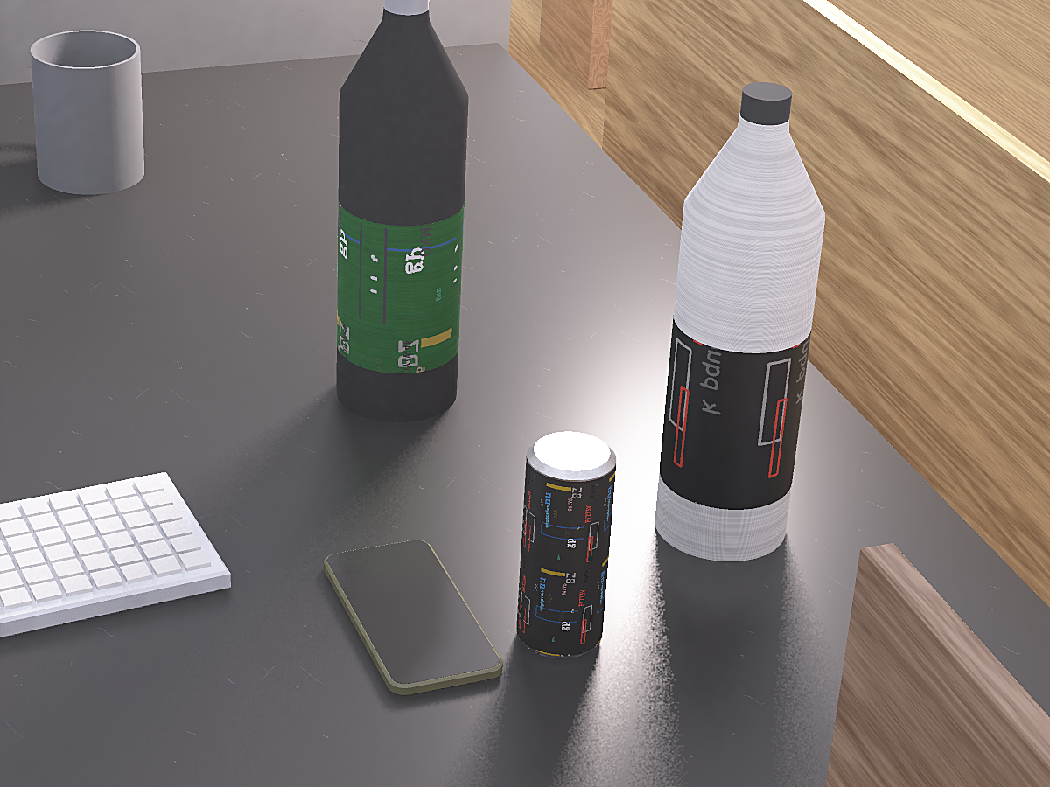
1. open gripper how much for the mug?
About 0.09 m across.
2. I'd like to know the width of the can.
Maybe 0.05 m.
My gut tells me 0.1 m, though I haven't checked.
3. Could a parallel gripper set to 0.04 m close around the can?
nope
